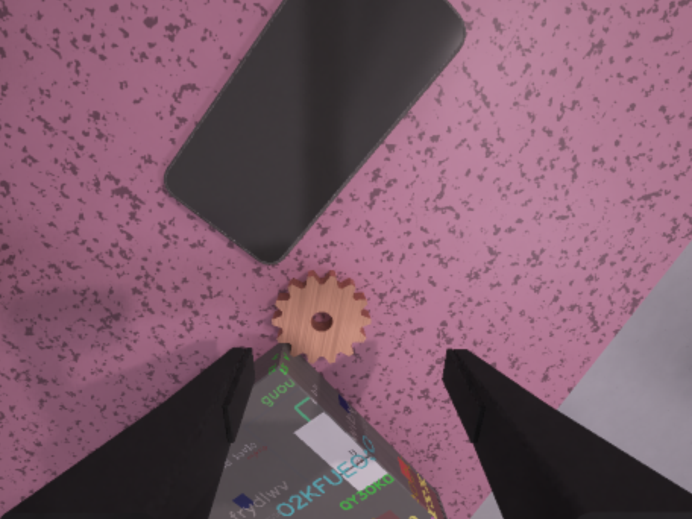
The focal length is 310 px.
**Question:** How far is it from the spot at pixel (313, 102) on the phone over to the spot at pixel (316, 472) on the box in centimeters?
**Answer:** Roughly 19.7 cm.

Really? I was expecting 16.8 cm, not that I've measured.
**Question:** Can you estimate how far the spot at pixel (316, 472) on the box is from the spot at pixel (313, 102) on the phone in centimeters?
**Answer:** Roughly 19.7 cm.

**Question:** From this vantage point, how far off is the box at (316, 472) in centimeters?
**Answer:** Roughly 17.8 cm.

